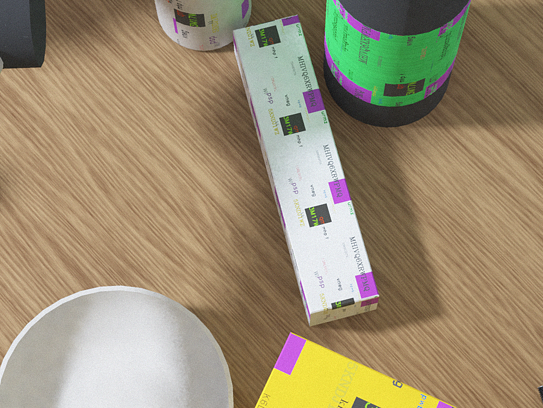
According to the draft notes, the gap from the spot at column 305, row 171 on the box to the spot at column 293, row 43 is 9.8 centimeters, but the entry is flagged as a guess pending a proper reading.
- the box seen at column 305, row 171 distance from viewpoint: 97.6 centimeters.
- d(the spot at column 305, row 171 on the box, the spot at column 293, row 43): 9 centimeters.
